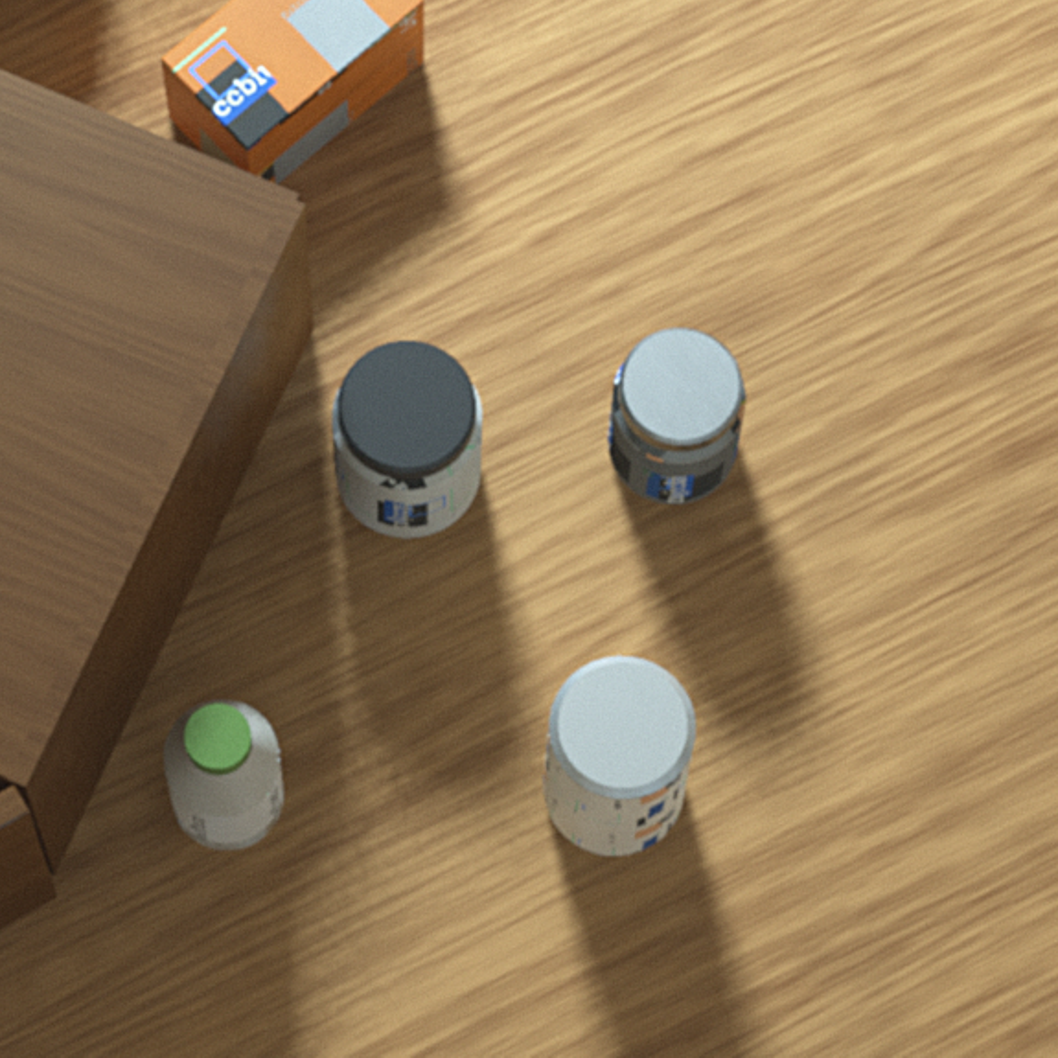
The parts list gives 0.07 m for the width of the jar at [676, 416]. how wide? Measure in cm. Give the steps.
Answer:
True size = 7.0 cm (given)
Answer: 7.0 cm
